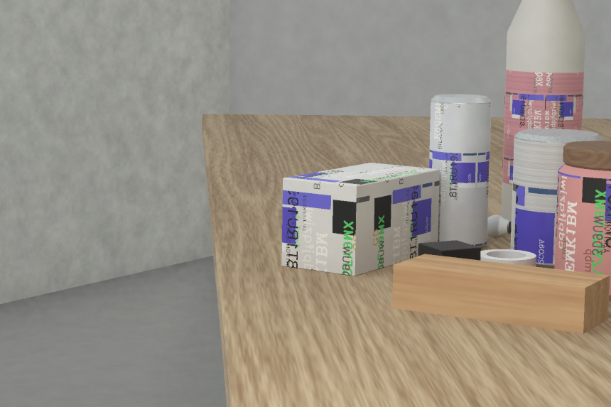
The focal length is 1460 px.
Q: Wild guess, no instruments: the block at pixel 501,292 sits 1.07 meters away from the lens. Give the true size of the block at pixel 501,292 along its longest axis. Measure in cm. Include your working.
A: Distance ≈ 102.8 cm
Edge pixels: (393, 280), (608, 306)
Size in the image = √((608 − 393)² + (306 − 280)²) = 217 px
Physical size = distance × size in the image / focal length = 102.8 × 217 / 1460 = 15.3 cm
